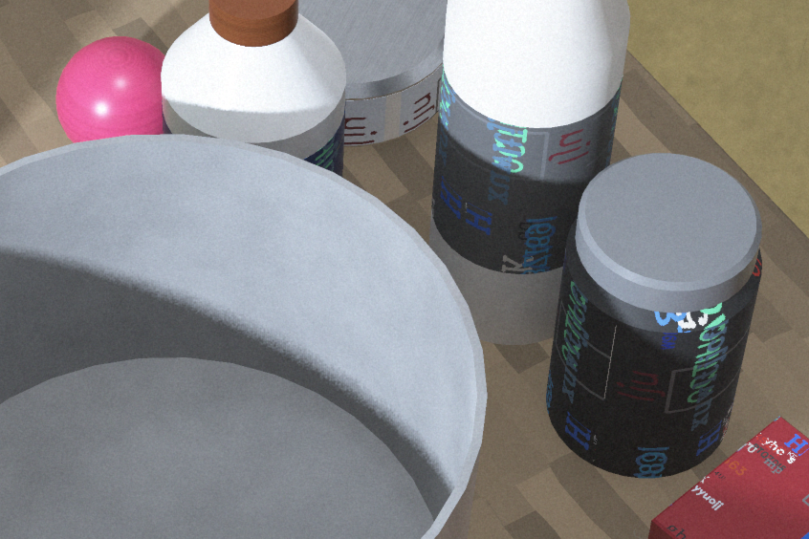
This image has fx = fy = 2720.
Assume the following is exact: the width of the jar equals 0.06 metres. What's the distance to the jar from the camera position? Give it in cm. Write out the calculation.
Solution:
Actual size = 6.0 cm (from the question)
Endpoints: (559, 295), (747, 335)
Apparent size = sqrt((747 - 559)^2 + (335 - 295)^2) = 192 px
Distance = focal length * actual size / apparent size = 2720 * 6.0 / 192 = 85.0 cm
